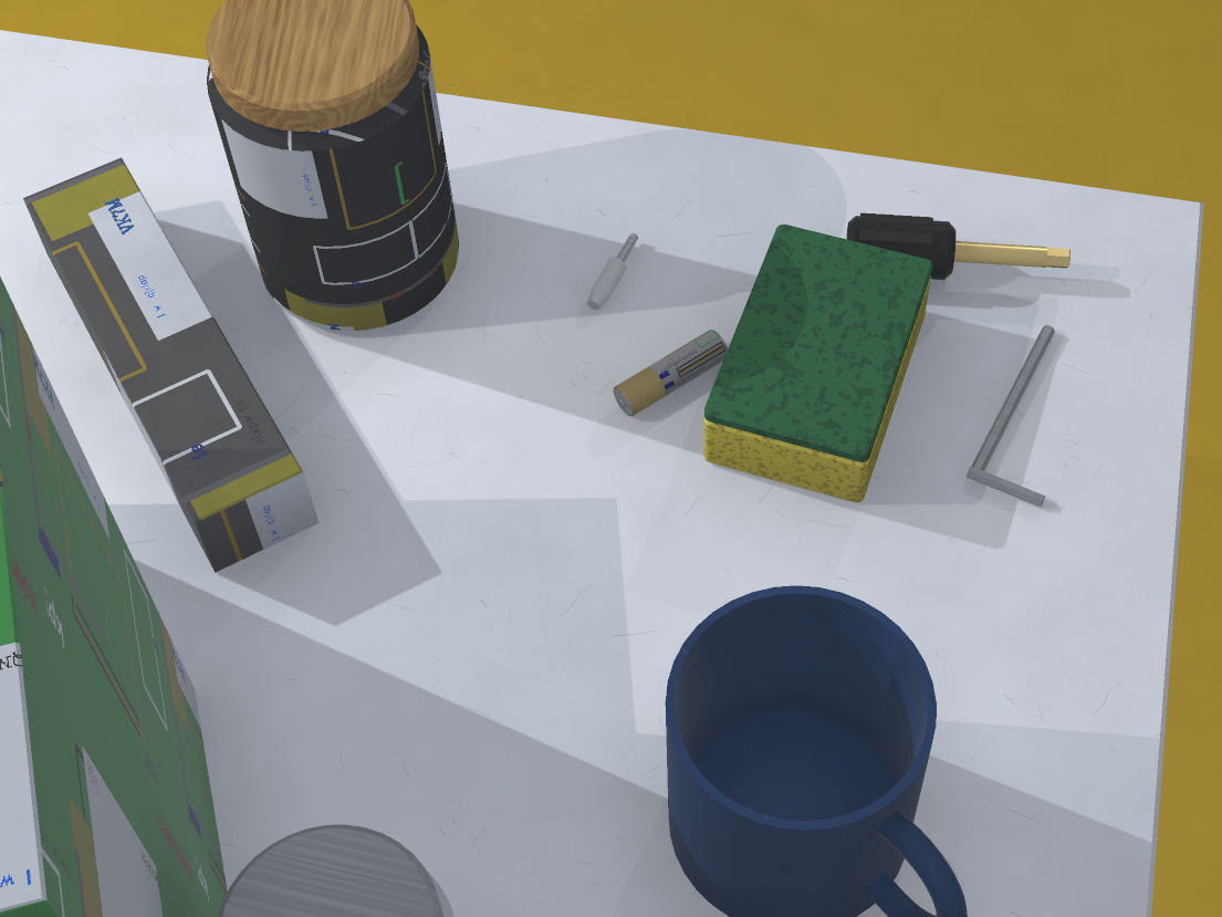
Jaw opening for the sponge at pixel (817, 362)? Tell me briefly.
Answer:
7 centimetres wide.
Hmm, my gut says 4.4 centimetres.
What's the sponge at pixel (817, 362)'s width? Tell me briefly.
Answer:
It's about 7 centimetres across.
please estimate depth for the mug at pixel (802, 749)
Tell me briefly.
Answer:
70.3 centimetres.
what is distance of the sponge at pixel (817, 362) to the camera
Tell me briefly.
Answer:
76.3 centimetres from the camera.
